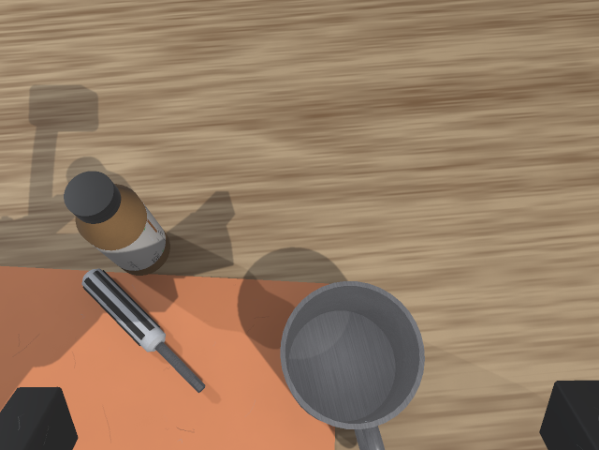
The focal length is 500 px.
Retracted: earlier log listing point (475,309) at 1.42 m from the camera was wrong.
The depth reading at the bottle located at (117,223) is 0.31 m.
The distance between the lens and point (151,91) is 0.46 m.
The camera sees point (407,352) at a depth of 0.32 m.
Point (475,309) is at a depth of 0.39 m.
